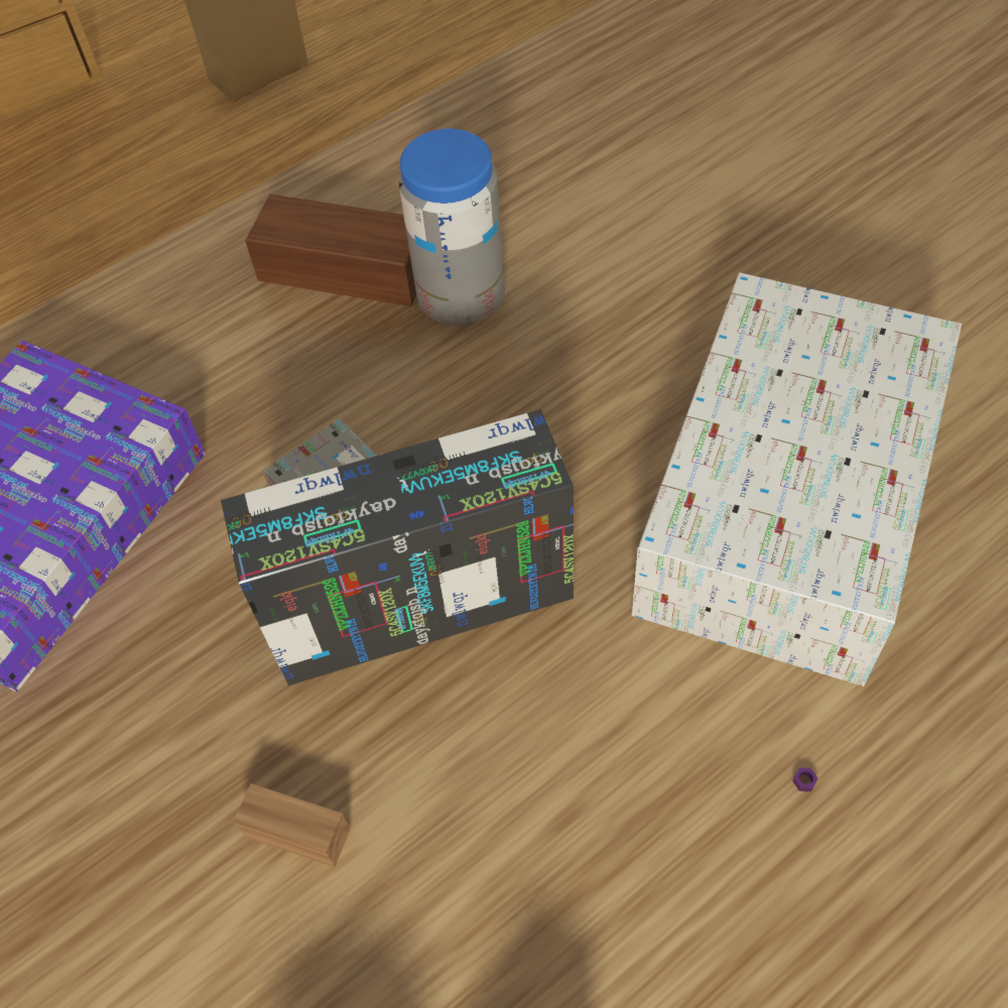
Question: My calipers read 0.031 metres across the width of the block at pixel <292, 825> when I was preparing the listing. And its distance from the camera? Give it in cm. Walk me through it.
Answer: Actual size ≈ 3.1 cm (from the question)
Endpoints: (283, 848), (300, 800)
Apparent size = √((300 - 283)² + (848 - 800)²) = 51 px
Focal length ≈ 1180 px
Depth = focal length · actual size / apparent size = 1180 · 3.1 / 51 = 71.7 cm
